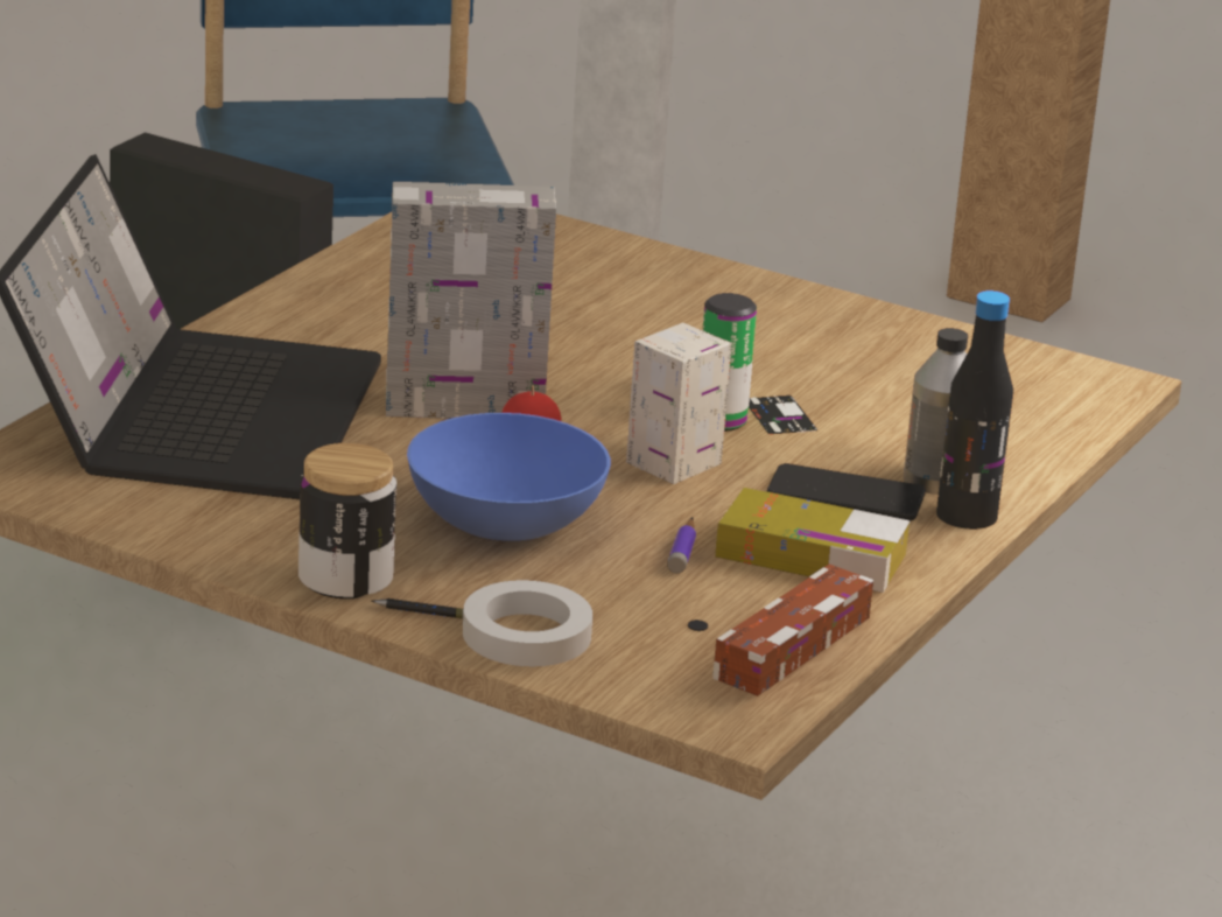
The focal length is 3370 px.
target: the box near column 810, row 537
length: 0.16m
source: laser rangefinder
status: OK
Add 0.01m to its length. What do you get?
0.17m.

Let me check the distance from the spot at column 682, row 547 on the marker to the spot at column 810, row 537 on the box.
0.11m.

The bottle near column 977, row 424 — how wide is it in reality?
0.06m.

